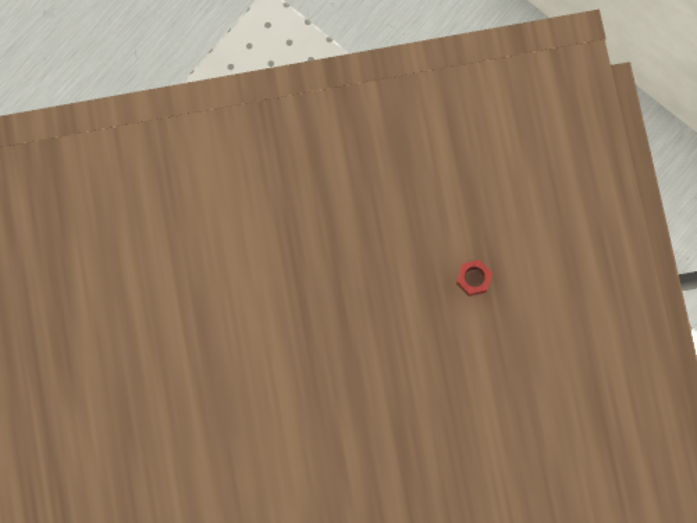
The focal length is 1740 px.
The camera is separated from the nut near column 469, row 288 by 27.9 inches.
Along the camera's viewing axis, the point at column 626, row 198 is 28.4 inches out.
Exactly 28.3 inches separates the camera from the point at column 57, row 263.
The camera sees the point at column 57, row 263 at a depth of 28.3 inches.
